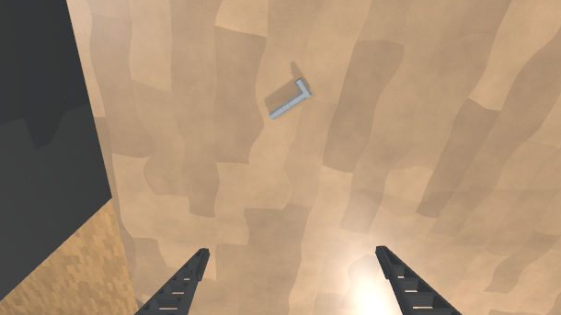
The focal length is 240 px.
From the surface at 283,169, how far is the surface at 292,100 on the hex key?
7.3cm
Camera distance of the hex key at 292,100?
20.6cm
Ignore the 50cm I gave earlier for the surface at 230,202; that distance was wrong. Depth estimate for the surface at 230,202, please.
26.6cm
